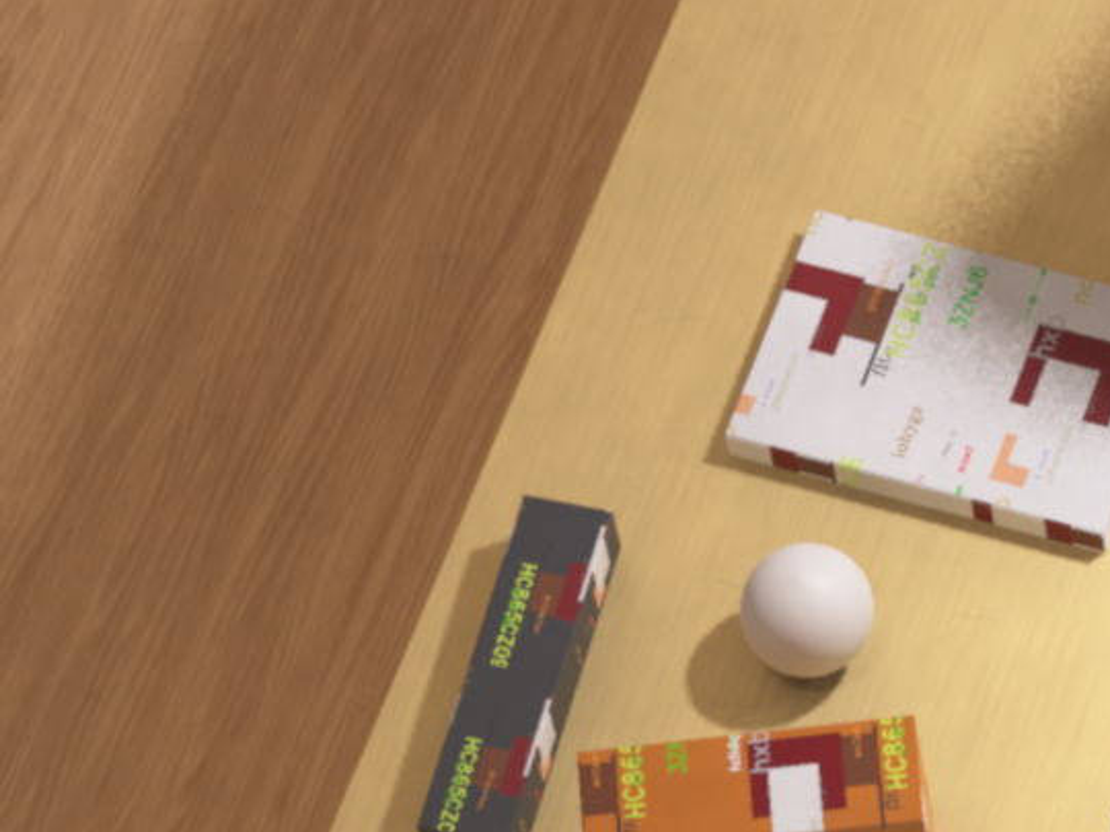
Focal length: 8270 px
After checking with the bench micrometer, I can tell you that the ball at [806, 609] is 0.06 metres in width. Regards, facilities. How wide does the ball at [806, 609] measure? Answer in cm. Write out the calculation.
Physical span = 6.0 cm (as stated)
No estimate is needed, so the answer is 6.0 cm.
